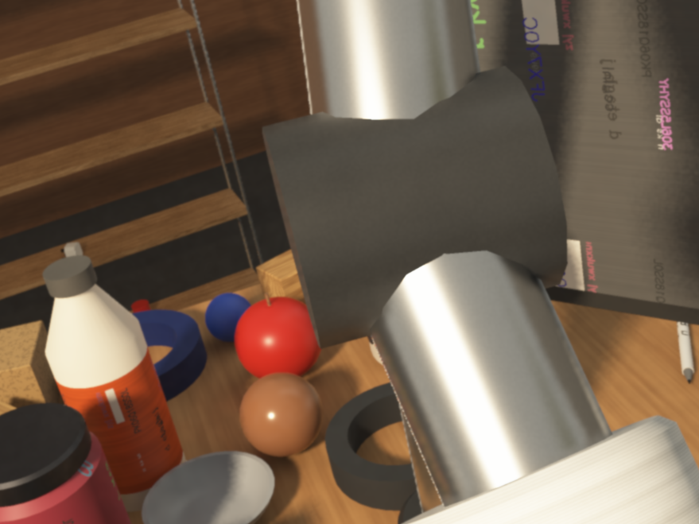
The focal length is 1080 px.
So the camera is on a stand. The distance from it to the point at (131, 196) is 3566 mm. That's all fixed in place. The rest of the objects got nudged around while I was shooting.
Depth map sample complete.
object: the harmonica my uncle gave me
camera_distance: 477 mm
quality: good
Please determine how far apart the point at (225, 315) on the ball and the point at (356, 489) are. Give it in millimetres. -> 230 mm.
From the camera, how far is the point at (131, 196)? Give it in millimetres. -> 3566 mm.
